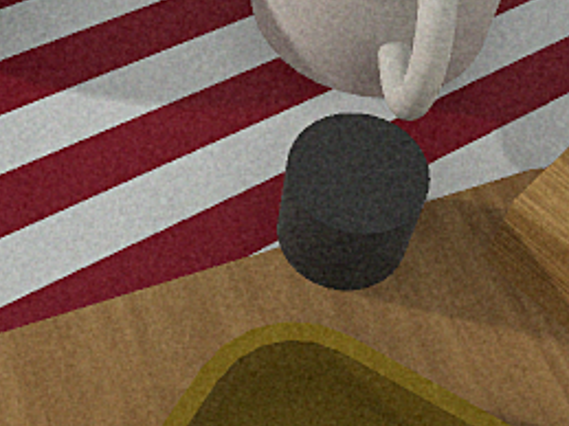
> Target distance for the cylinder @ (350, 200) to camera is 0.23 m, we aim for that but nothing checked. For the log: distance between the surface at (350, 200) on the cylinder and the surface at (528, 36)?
0.121 m
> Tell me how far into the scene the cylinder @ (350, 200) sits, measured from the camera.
0.255 m
